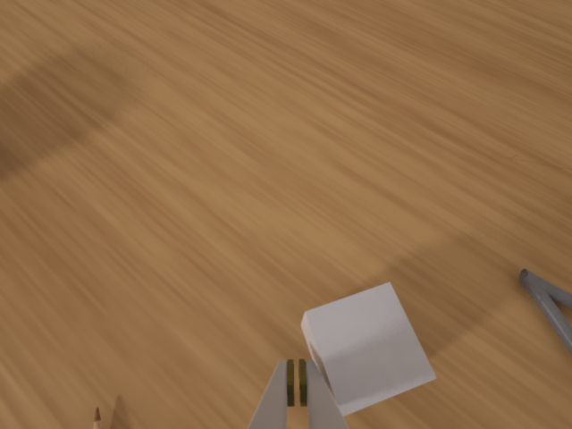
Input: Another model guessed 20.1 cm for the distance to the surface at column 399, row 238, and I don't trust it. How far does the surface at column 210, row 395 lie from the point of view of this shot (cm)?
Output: 14.4
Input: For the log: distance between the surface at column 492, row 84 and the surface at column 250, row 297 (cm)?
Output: 22.6
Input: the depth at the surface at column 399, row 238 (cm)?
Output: 17.9
